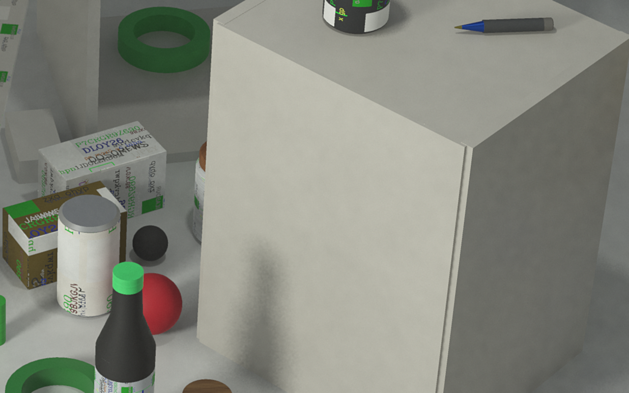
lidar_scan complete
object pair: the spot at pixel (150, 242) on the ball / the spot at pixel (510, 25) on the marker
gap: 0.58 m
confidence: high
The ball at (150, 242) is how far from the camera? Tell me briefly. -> That's 3.34 m.
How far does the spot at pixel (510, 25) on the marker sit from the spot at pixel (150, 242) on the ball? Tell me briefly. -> I get 0.58 m.
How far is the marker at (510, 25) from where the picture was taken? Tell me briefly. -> It's 3.01 m away.
